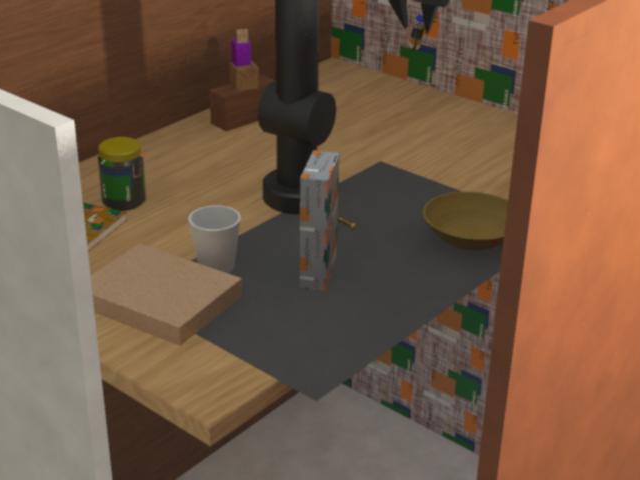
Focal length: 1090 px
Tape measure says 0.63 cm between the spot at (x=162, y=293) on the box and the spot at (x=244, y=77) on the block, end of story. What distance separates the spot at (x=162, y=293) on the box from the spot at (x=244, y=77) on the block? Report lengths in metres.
It looks closer to 0.63 metres, so I'd double-check that 0.63 cm.

